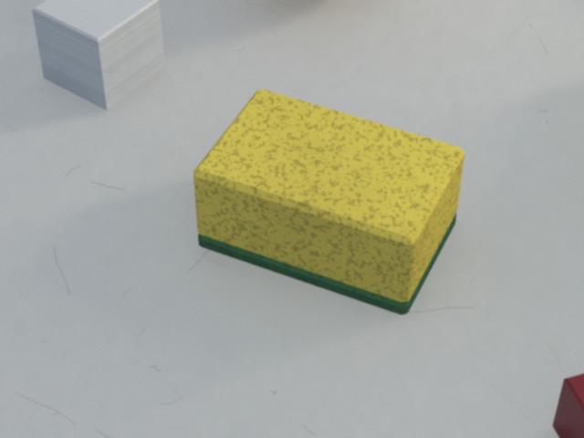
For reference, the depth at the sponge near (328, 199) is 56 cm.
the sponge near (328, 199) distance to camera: 56 cm
